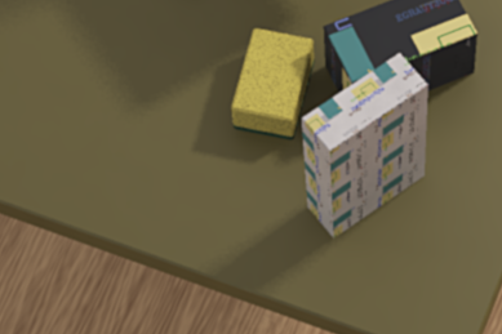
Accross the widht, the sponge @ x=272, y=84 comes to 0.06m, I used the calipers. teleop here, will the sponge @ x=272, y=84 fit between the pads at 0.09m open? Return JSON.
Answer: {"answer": true}
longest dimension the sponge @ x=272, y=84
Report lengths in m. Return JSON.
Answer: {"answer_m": 0.09}
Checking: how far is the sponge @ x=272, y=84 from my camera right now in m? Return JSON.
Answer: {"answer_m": 1.99}
